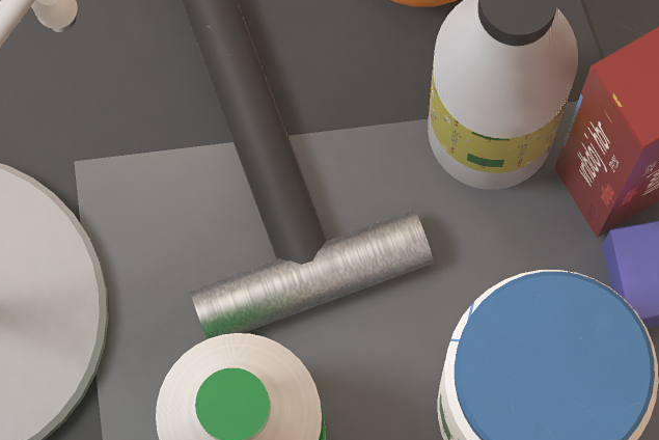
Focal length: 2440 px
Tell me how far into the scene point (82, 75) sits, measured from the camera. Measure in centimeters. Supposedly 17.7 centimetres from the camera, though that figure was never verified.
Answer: 116
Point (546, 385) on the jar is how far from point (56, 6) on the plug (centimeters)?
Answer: 24.8
